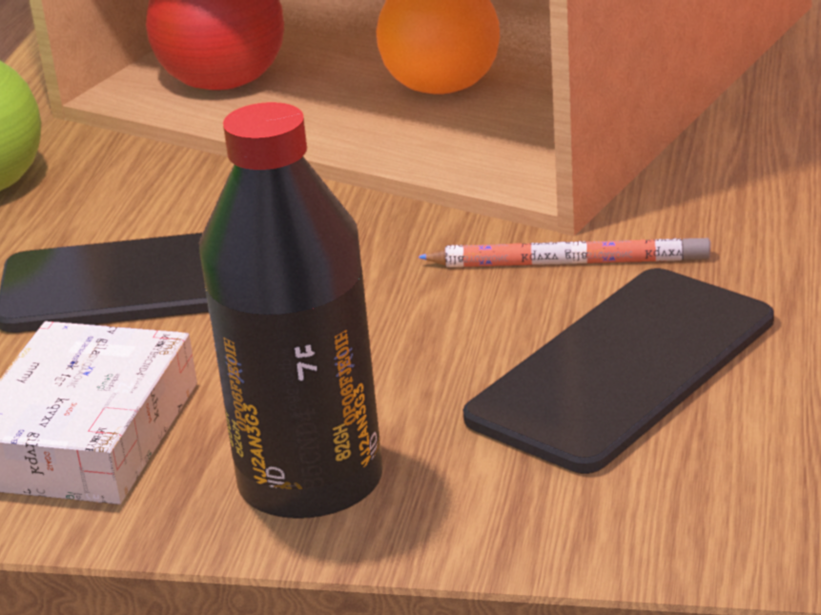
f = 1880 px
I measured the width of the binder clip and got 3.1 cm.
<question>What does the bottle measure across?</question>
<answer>That'd be about 6 cm.</answer>
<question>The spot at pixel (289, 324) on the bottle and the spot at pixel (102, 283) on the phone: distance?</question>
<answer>~23.2 cm</answer>
